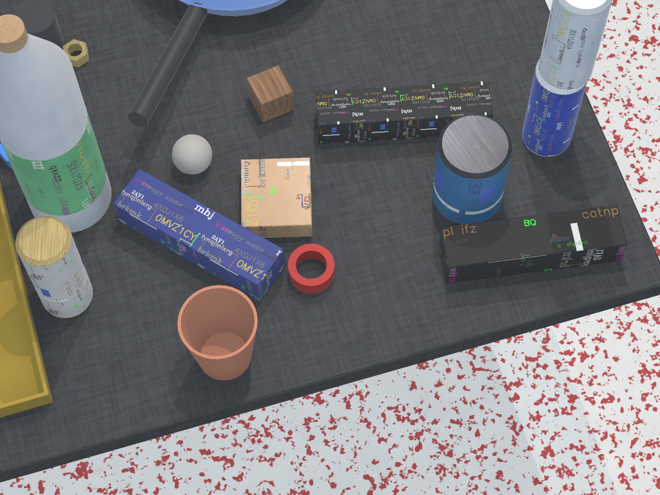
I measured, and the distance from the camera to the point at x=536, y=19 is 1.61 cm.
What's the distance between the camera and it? 1.61 cm can't be right. It looks like about 1.61 m.
